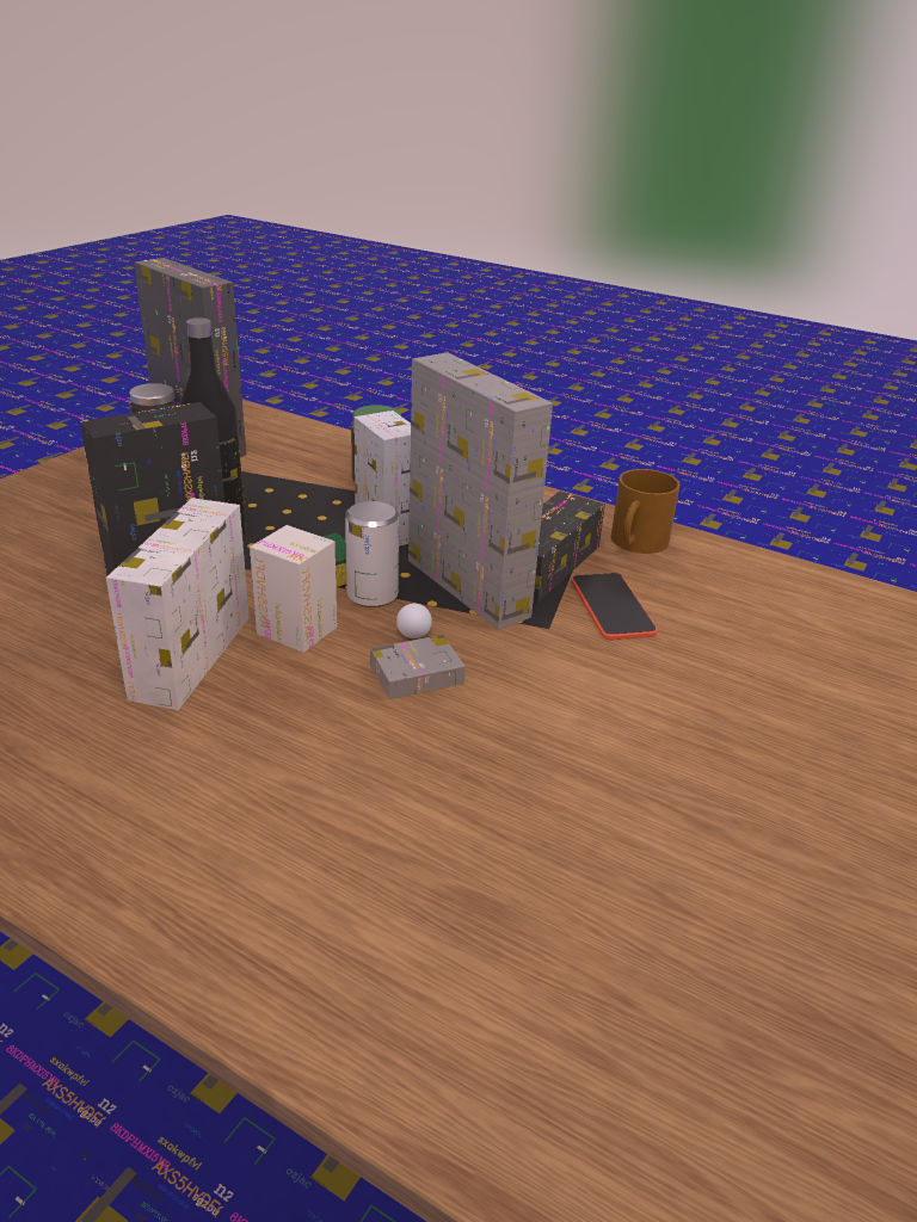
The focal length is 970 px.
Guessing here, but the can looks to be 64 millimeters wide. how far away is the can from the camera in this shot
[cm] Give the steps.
True size ~ 6.4 cm
Edges: (346, 554), (398, 554)
Size in pixels = 398 - 346 = 52 px
Distance from the camera = focal length * true size / size in pixels = 970 * 6.4 / 52 = 119.4 cm
